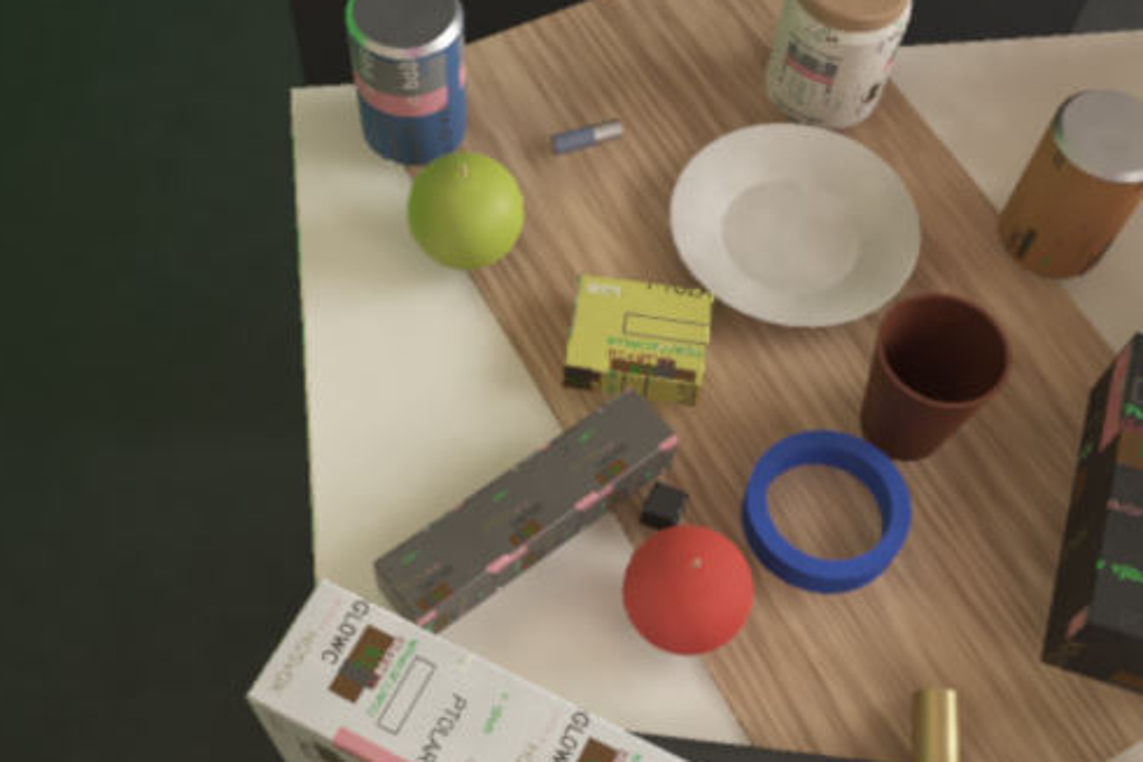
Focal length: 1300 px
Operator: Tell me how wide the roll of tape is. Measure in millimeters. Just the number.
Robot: 96
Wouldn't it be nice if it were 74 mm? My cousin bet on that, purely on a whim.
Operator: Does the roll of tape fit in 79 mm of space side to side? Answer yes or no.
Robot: no
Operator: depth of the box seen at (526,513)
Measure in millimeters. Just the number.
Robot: 751
